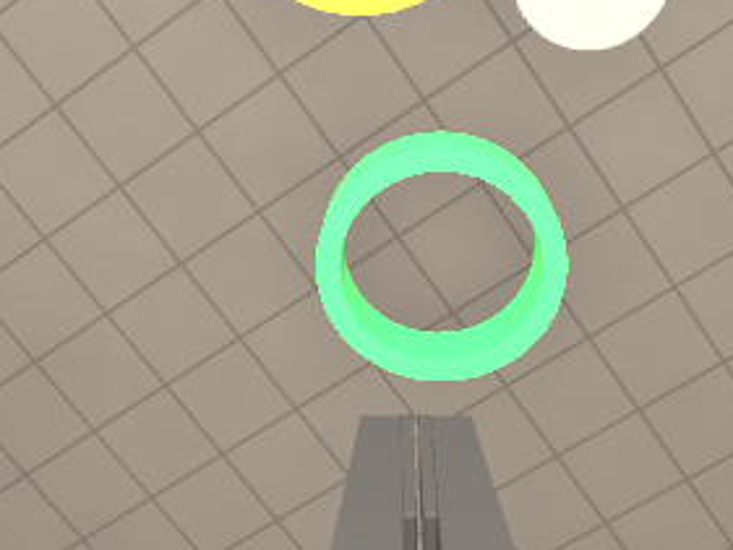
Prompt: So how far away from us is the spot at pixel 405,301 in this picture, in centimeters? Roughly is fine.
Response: 38 cm

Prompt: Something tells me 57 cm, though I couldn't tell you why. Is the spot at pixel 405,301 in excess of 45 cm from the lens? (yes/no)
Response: no

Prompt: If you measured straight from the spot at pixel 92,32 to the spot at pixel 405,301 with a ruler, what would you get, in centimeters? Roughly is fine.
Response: 16 cm

